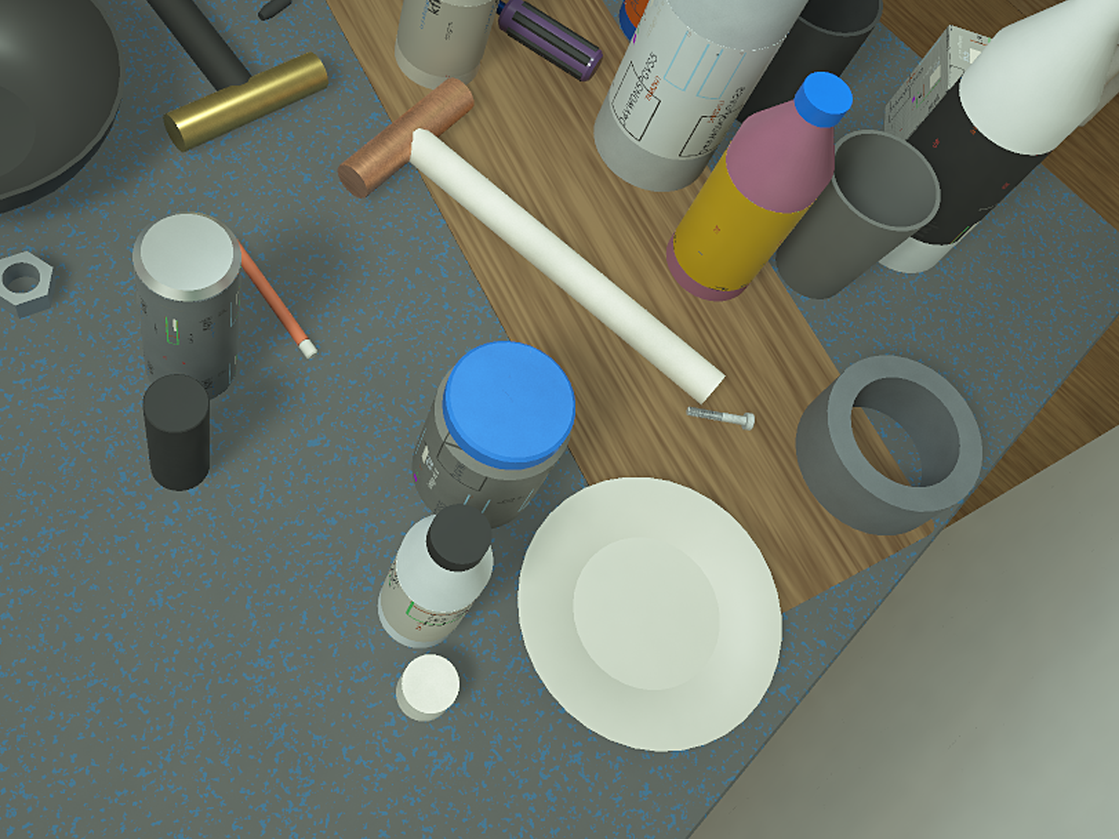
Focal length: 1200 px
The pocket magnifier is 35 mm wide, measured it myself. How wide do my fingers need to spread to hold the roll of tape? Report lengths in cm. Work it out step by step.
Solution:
Distance from the camera ≈ 77.7 cm
Opposite edges: (825, 508), (952, 388)
Size in the image = √((952 - 825)² + (508 - 388)²) = 175 px
Real size = distance from the camera × size in the image / focal length = 77.7 × 175 / 1200 = 11.3 cm
